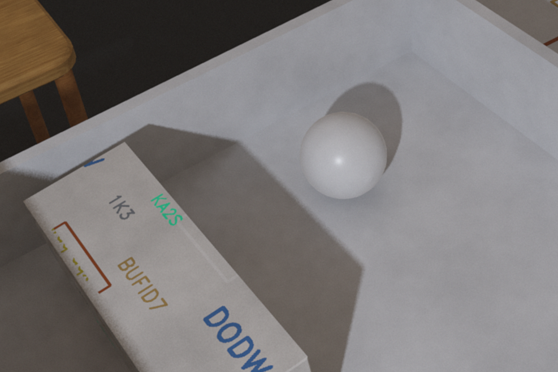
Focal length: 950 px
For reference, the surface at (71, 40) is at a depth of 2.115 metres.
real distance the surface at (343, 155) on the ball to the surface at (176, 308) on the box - 0.163 metres
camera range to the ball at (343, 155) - 0.593 metres
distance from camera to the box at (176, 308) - 0.488 metres
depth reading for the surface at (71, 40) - 2.115 metres
